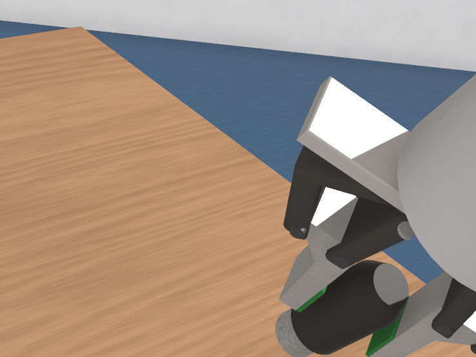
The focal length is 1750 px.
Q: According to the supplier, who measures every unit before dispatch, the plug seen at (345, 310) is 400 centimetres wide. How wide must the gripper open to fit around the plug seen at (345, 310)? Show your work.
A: 400 centimetres can't be right, so I'll go by the picture.
Distance from the camera ≈ 52.3 cm
Edges: (329, 284), (357, 340)
Apparent size = √((357 − 329)² + (340 − 284)²) = 63 px
Real size = distance from the camera × apparent size / focal length = 52.3 × 63 / 1750 = 1.9 cm
